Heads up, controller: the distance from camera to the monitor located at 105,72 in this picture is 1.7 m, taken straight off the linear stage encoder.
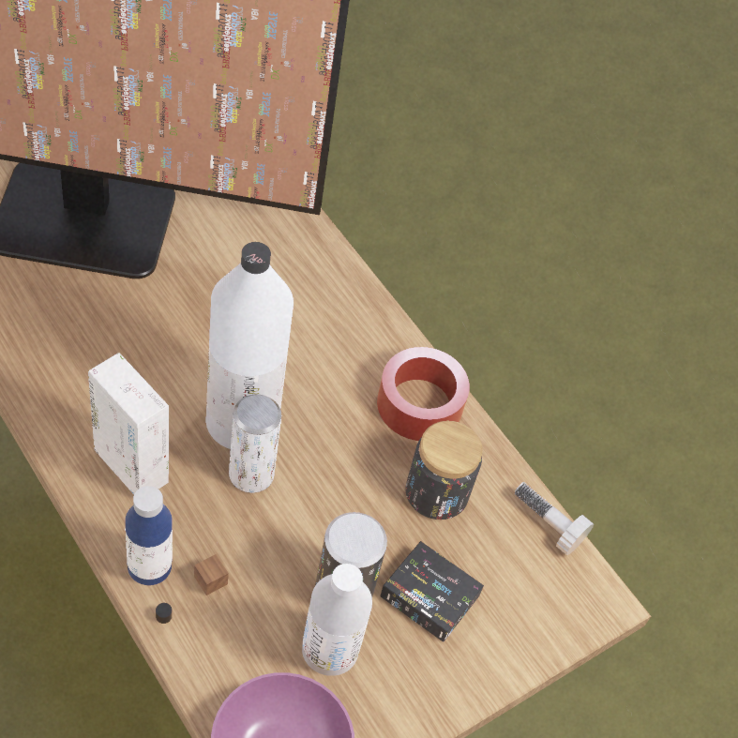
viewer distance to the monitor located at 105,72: 1.7 m
